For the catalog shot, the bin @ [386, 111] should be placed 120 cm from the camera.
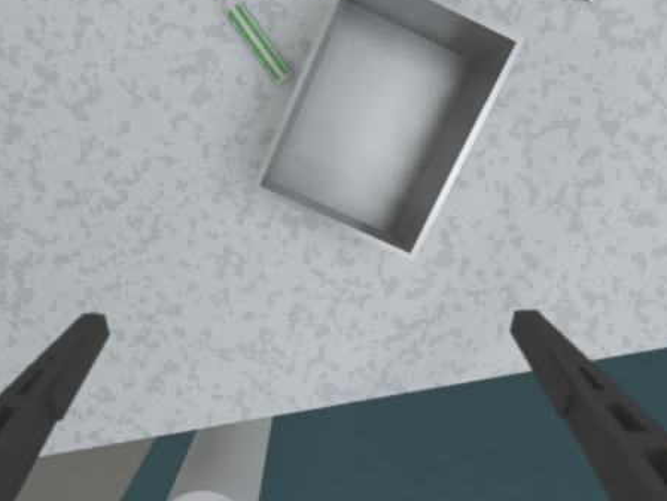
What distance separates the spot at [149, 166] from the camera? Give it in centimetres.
40.7 cm
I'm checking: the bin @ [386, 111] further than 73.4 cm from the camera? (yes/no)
no
